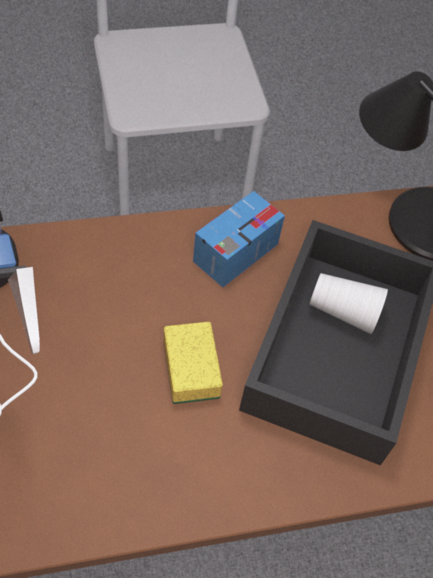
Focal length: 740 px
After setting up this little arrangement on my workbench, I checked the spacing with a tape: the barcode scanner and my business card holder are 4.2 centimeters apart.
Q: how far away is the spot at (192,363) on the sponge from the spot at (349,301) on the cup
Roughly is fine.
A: 24 centimeters
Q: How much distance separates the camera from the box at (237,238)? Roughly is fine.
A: Close to 108 centimeters.
